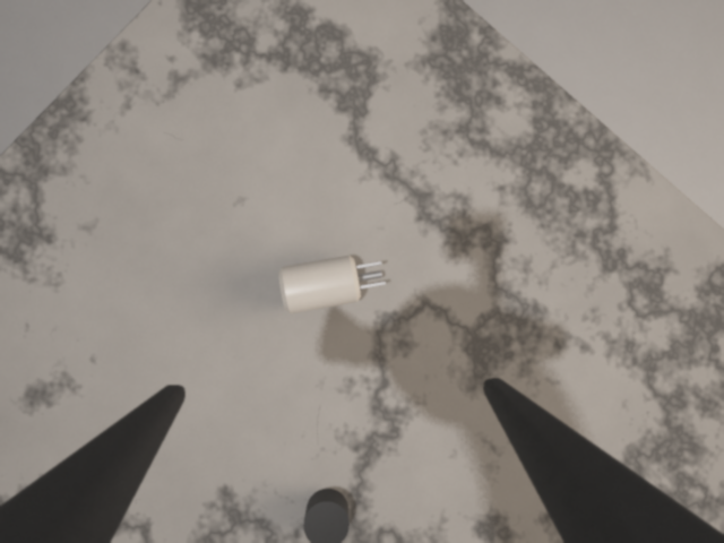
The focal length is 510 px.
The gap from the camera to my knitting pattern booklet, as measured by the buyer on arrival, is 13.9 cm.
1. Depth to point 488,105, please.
Its depth is about 34.9 cm.
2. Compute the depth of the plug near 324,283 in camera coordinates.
Close to 30.5 cm.
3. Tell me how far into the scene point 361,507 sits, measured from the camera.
About 32.9 cm.
